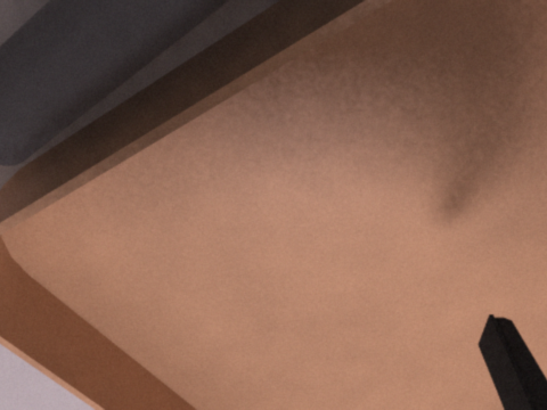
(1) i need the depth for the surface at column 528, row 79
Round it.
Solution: Approximately 11 cm.
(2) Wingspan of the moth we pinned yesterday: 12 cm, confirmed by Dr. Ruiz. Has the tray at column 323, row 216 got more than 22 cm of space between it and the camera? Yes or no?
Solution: No.
